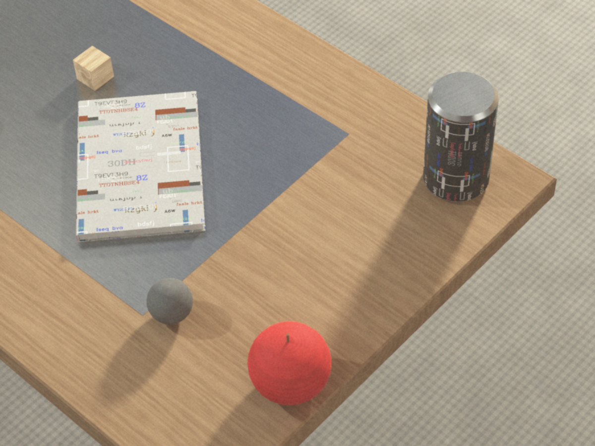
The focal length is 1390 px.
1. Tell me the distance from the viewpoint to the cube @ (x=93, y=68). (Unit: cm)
approx. 147 cm
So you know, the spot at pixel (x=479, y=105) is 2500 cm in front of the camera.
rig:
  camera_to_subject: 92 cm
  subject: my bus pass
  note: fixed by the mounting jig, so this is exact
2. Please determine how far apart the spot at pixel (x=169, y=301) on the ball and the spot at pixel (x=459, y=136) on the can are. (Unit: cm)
approx. 31 cm
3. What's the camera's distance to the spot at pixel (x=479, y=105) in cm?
It looks closer to 129 cm, so I'd double-check that 2500 cm.
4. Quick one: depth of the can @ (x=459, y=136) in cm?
approx. 130 cm
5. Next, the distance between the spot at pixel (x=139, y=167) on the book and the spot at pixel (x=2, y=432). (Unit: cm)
approx. 85 cm
